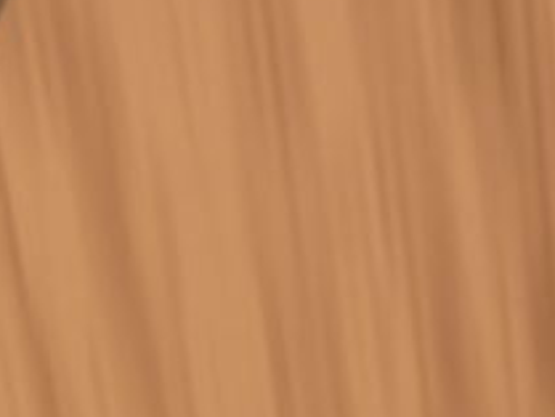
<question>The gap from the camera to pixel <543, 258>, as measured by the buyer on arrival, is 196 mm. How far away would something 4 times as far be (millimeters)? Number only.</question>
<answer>784</answer>
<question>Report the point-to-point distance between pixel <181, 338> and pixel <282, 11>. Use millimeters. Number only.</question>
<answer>46</answer>
